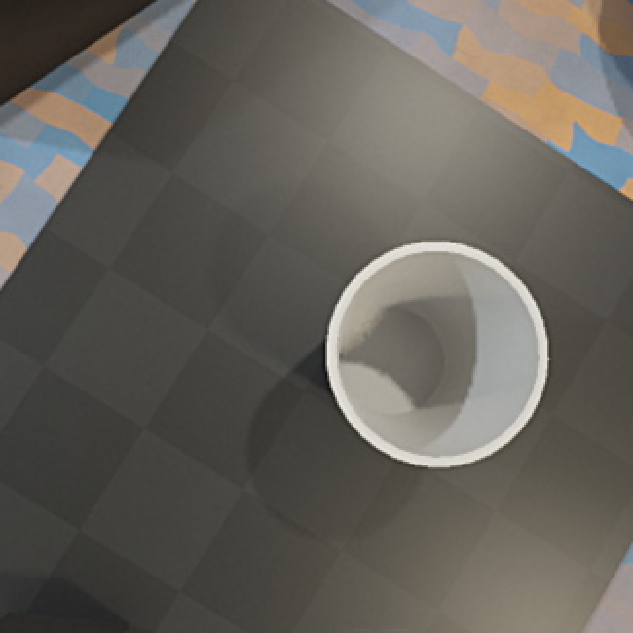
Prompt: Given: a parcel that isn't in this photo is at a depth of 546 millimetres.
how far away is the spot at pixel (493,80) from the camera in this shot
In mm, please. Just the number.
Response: 367

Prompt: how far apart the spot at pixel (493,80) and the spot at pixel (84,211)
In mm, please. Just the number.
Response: 194

